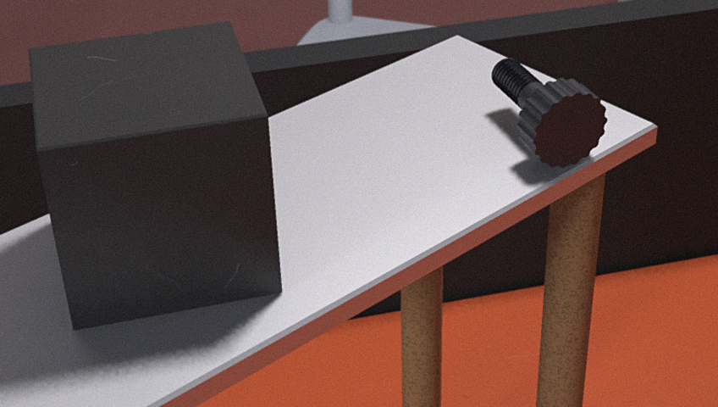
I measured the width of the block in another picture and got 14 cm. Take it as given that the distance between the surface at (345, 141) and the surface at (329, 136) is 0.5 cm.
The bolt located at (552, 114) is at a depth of 30.1 cm.
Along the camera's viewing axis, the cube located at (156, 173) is 24.7 cm out.
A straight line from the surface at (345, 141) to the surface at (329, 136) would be 0.5 cm long.
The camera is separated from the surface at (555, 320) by 34.8 cm.
